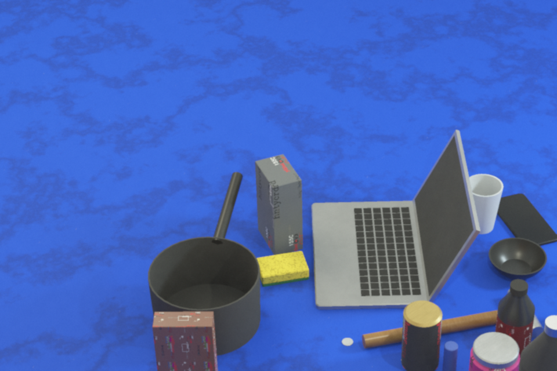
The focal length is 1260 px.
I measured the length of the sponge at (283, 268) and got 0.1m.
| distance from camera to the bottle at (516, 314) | 2.35m |
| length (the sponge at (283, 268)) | 0.1m |
